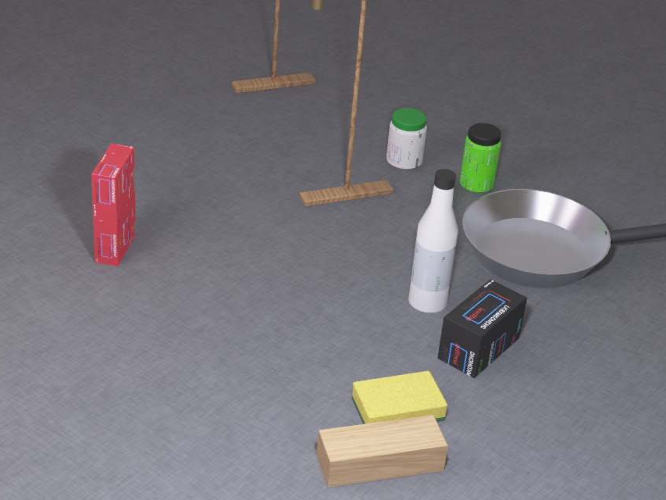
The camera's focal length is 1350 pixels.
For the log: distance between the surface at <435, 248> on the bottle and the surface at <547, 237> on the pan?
0.32 meters
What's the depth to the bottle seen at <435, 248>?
1.99 meters
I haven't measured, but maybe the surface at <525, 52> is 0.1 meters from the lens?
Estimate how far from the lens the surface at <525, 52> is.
2.79 meters
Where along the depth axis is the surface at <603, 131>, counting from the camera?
2.55 meters
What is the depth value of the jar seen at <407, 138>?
2.34 meters
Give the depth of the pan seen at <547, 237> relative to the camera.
2.24 meters
